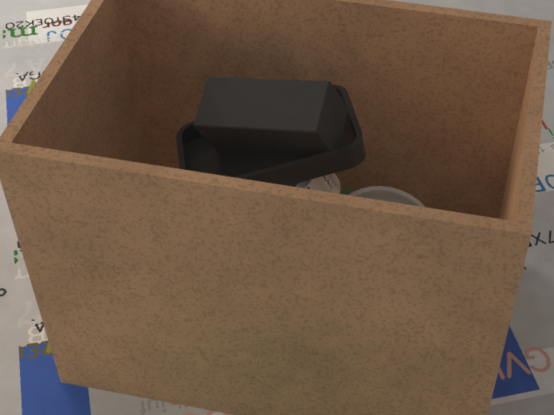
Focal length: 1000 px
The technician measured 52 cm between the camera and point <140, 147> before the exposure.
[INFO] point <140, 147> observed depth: 52 cm.
